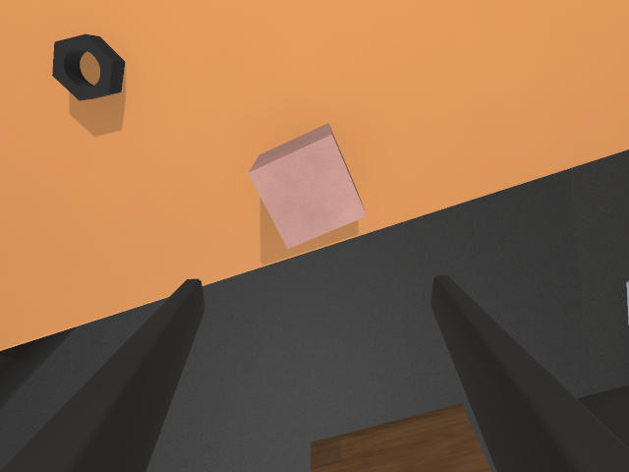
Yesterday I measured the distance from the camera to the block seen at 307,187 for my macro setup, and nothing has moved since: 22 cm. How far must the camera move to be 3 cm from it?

19 cm

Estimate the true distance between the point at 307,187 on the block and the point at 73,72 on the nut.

~15.6 cm

